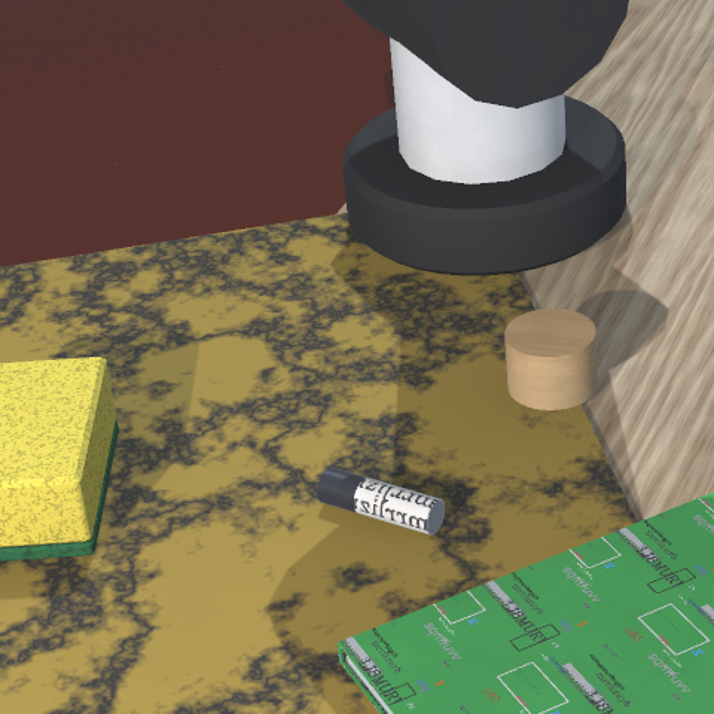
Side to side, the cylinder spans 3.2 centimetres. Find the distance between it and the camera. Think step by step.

True size = 3.2 cm (your figure)
Endpoints: (505, 361), (596, 357)
Apparent size = √((596 - 505)² + (361 - 357)²) = 91 px
Focal length ≈ 2100 px
Depth = focal length × true size / apparent size = 2100 × 3.2 / 91 = 73.8 cm
